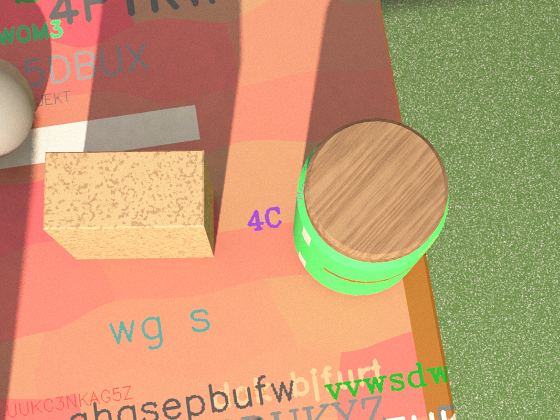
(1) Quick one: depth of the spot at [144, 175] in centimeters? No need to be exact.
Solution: 53cm
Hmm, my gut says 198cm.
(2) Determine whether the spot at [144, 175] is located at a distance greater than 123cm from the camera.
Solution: no
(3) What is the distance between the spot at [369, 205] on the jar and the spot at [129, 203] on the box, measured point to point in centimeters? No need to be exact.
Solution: 11cm
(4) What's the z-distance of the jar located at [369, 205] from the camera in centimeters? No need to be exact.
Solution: 50cm
